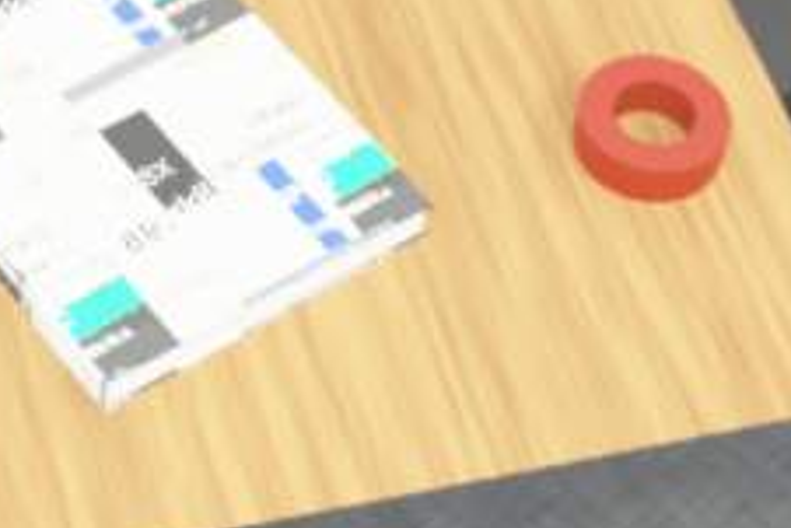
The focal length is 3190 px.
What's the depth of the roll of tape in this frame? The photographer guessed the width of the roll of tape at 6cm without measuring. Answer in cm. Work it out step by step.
Actual size ≈ 5.5 cm
Endpoints: (579, 111), (722, 146)
Size in pixels = √((722 - 579)² + (146 - 111)²) = 147 px
Depth = focal length × actual size / size in pixels = 3190 × 5.5 / 147 = 119.4 cm
